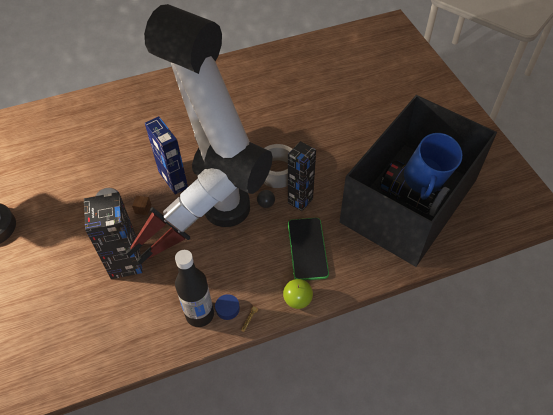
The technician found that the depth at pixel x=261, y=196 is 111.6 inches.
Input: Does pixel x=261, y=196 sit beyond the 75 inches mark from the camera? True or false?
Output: True.
